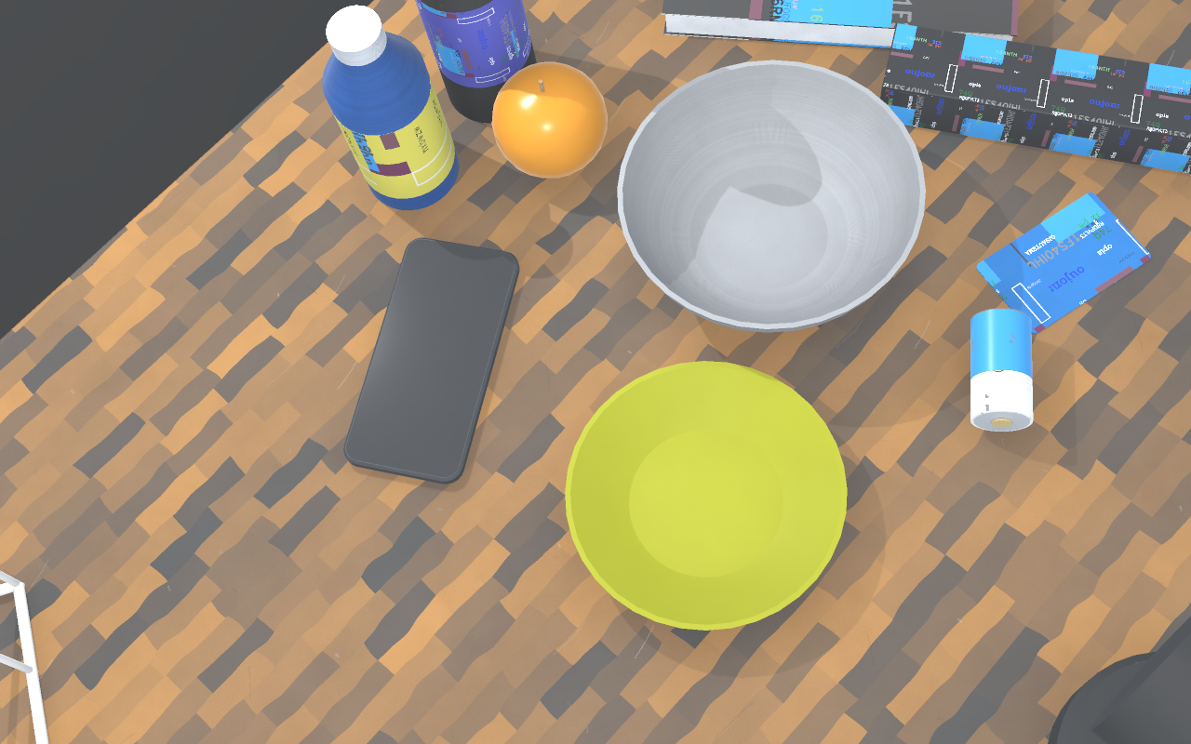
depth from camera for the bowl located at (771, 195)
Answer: 87 centimetres
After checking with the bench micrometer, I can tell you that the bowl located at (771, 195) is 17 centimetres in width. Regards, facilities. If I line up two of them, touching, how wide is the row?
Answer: 34 centimetres
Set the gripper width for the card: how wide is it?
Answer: 5 centimetres
